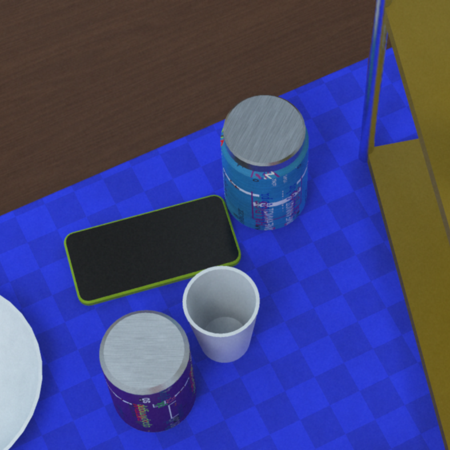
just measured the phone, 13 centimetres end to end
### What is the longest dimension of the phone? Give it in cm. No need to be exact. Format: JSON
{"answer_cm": 13}

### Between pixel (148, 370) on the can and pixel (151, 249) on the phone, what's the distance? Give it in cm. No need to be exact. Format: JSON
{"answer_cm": 16}

